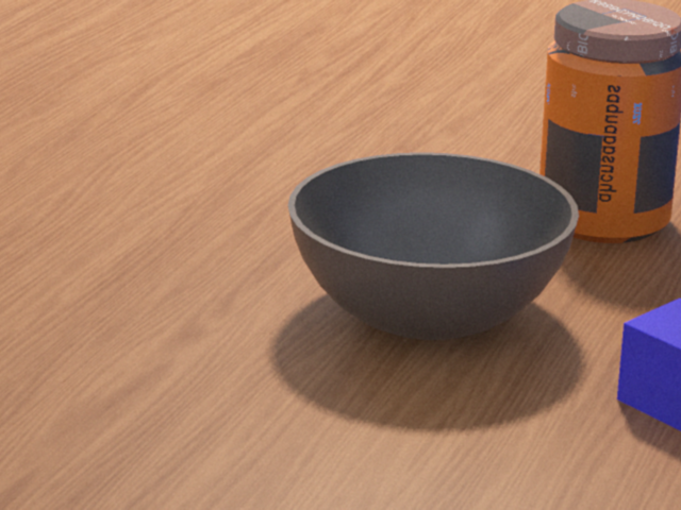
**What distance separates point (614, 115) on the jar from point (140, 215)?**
258 mm

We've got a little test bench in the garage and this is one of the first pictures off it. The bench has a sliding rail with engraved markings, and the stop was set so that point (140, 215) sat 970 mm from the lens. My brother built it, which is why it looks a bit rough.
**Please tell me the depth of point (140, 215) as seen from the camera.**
970 mm

